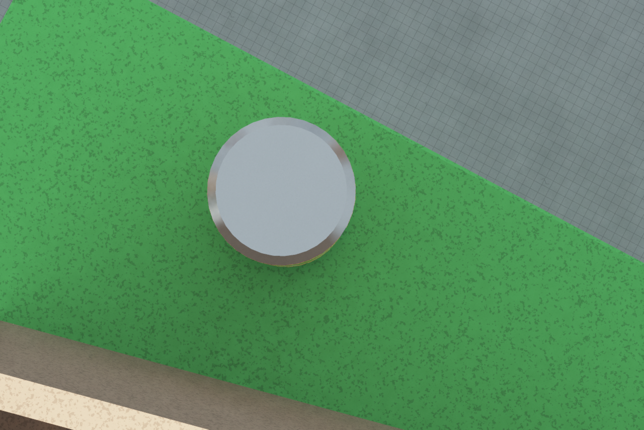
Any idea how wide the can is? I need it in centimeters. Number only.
6.5

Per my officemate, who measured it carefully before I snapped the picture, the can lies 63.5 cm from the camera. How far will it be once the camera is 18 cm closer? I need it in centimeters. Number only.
45.5

